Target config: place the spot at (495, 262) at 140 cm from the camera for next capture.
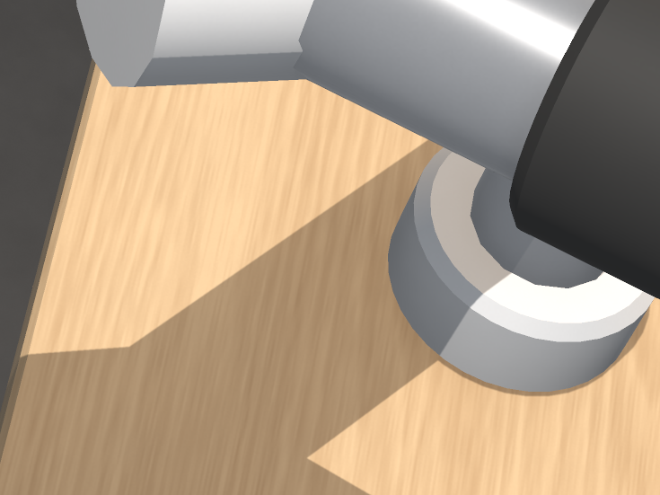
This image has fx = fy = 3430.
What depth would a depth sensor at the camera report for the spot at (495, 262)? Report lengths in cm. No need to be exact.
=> 102 cm.
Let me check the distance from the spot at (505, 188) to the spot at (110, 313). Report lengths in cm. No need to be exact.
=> 12 cm.
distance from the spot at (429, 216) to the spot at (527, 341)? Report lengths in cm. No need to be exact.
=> 5 cm.
